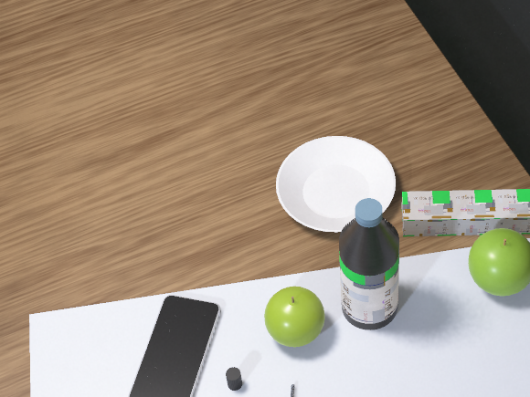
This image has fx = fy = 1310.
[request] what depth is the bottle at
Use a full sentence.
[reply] The distance between the lens and the bottle is 4.7 ft.
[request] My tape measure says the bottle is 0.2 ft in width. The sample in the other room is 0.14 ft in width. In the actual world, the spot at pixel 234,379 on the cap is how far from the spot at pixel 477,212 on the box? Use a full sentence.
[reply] The vector from the spot at pixel 234,379 on the cap to the spot at pixel 477,212 on the box has a length of 1.1 ft.
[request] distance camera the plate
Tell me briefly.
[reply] The depth of the plate is 5.1 ft.
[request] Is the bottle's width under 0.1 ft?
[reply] no
